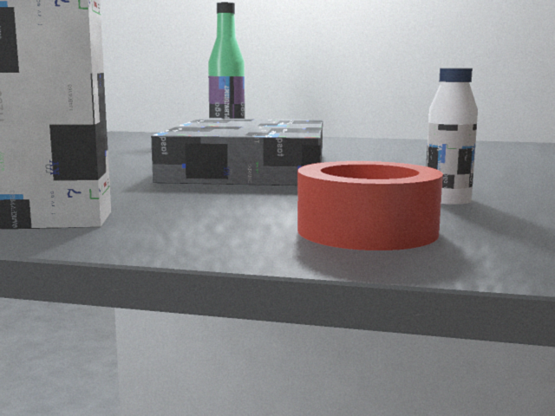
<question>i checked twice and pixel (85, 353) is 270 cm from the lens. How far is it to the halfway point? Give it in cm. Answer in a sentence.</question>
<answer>That comes to 135 cm.</answer>
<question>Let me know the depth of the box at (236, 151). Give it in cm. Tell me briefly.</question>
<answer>95.6 cm.</answer>
